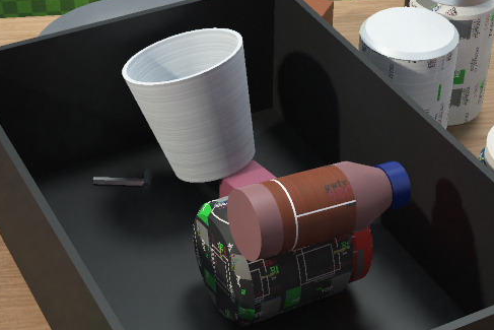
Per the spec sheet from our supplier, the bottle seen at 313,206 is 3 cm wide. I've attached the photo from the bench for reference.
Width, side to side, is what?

3 cm

